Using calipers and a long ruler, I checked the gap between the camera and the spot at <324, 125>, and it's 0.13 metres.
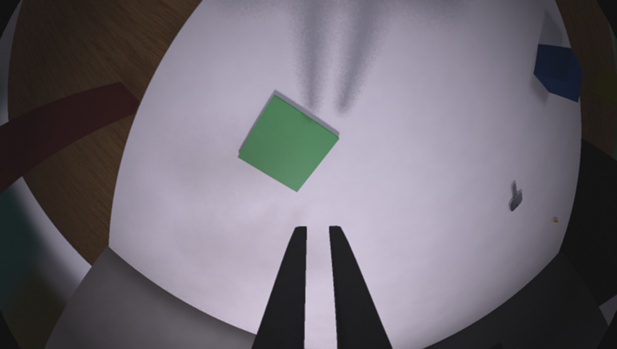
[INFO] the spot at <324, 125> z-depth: 0.13 metres.
